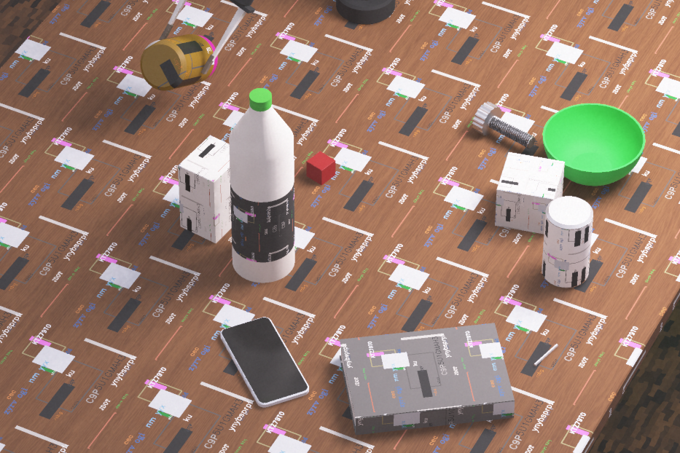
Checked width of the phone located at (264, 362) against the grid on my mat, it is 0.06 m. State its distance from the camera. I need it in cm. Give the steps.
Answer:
Actual size: about 6.0 cm, as given
Edge pixels: (241, 375), (287, 349)
Apparent size = sqrt((287 - 241)^2 + (375 - 349)^2) = 53 px
Focal length: about 3080 px
Distance from the camera = focal length * actual size / apparent size = 3080 * 6.0 / 53 = 348.7 cm
